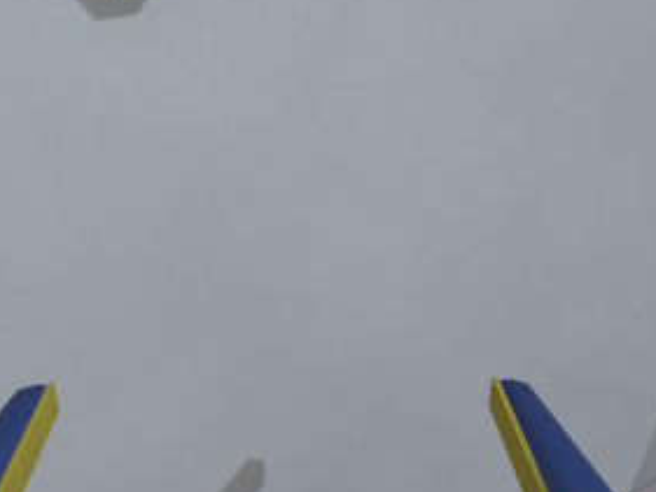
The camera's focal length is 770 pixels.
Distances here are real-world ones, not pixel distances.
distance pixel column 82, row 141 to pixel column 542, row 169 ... 103 millimeters
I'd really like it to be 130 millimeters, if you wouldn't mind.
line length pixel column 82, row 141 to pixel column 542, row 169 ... 103 millimeters
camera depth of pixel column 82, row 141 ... 135 millimeters
